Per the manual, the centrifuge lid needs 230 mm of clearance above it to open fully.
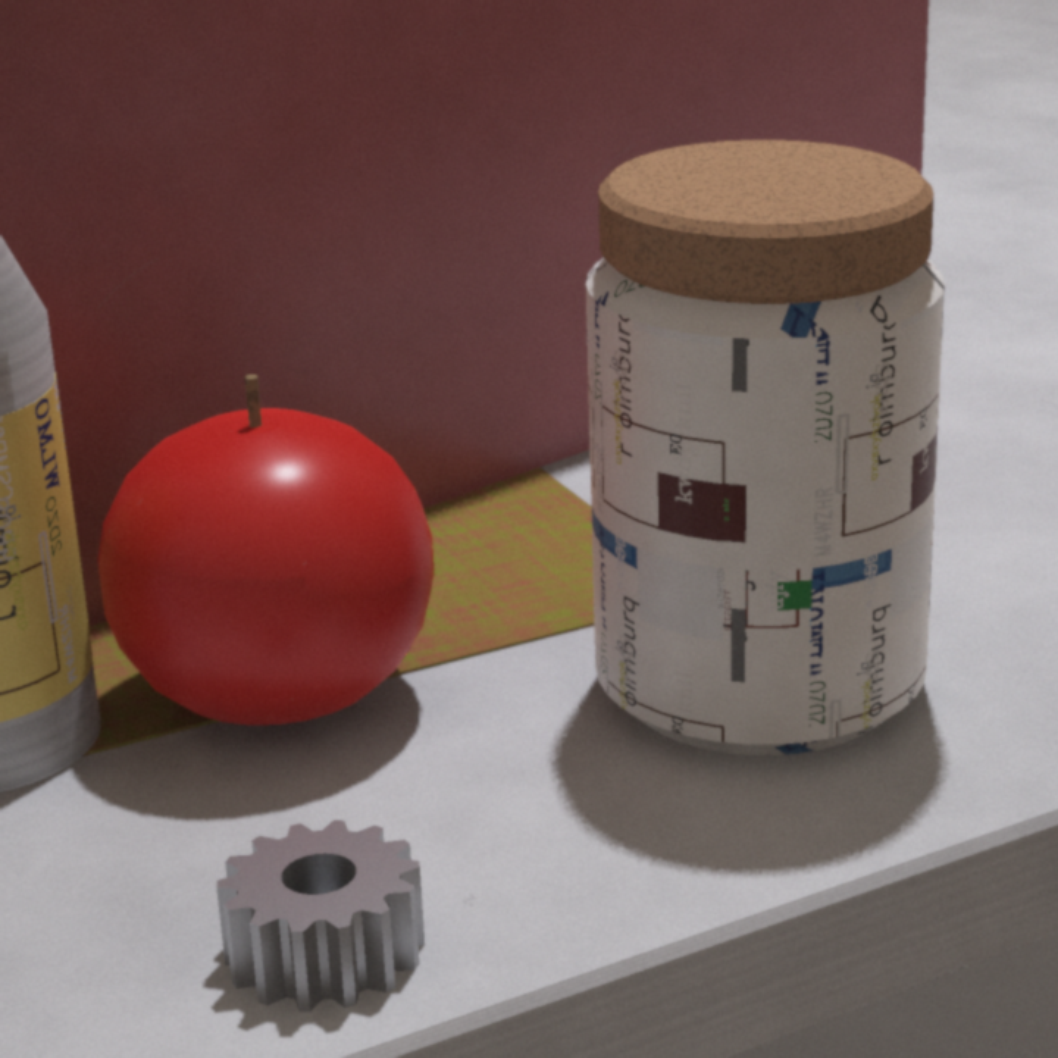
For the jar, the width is 68 mm.
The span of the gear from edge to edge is 33 mm.
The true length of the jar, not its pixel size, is 123 mm.
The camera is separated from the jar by 402 mm.
